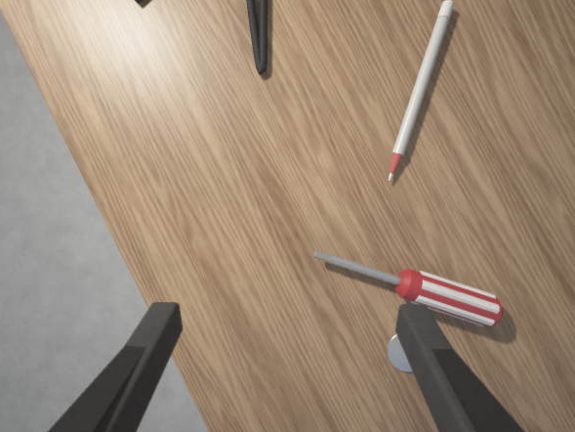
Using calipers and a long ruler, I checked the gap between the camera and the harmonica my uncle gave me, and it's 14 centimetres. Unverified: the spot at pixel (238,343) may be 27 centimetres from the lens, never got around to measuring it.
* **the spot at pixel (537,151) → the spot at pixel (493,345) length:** 13 centimetres
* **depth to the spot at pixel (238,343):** 21 centimetres
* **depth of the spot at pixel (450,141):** 20 centimetres
